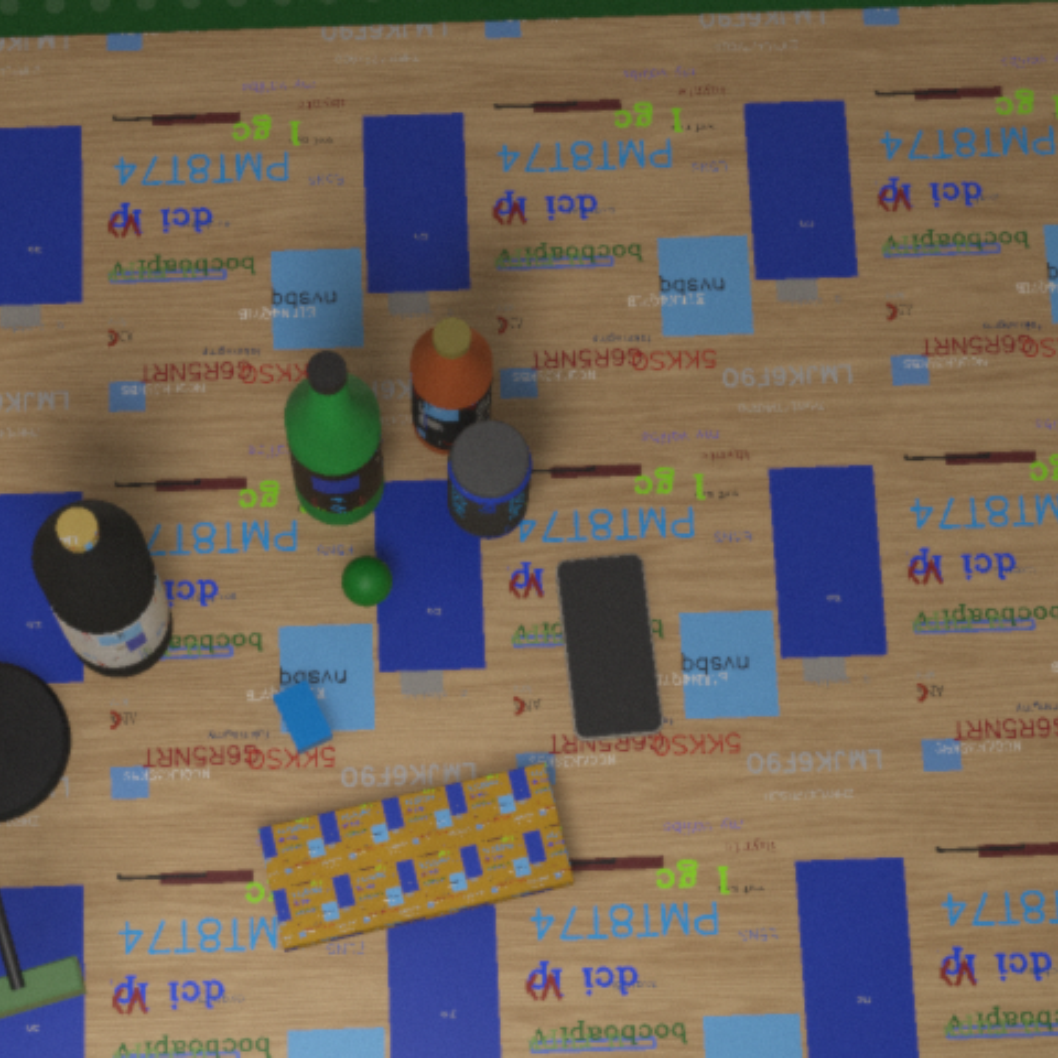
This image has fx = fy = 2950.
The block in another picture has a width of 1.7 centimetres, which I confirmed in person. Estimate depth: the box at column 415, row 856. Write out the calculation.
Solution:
Actual size ≈ 23.8 cm
Opposite edges: (272, 890), (558, 824)
Size in the image = √((558 - 272)² + (890 - 824)²) = 294 px
Depth = focal length × actual size / size in the image = 2950 × 23.8 / 294 = 238.8 cm
